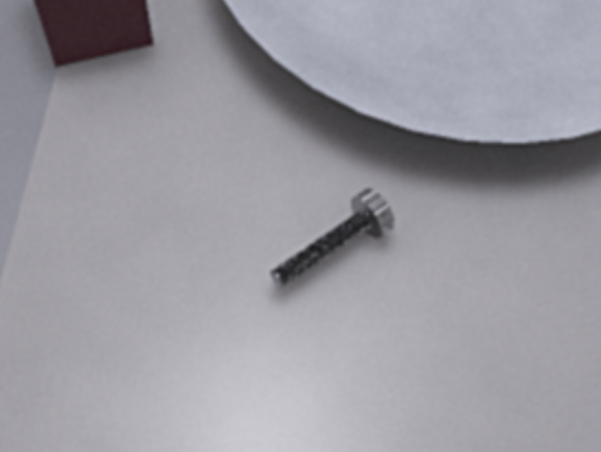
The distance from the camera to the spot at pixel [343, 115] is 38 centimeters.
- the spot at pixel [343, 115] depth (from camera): 38 centimeters.
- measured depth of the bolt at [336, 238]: 33.6 centimeters.
